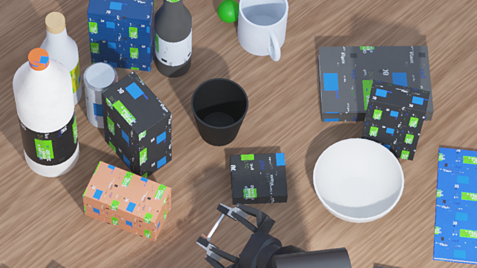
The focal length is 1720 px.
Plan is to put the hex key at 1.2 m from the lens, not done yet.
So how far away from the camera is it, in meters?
2.63
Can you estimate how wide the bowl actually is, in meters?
0.14
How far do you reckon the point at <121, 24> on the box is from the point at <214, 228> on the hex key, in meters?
0.36
